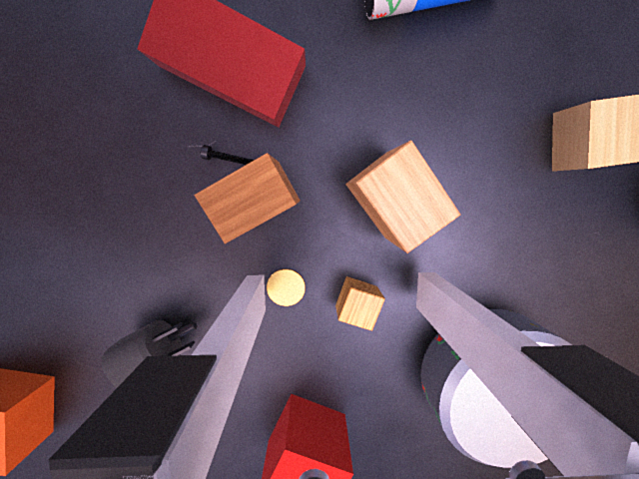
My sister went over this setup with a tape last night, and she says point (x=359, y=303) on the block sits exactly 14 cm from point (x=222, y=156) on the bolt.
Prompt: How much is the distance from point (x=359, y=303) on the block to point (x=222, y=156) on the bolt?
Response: 14 cm

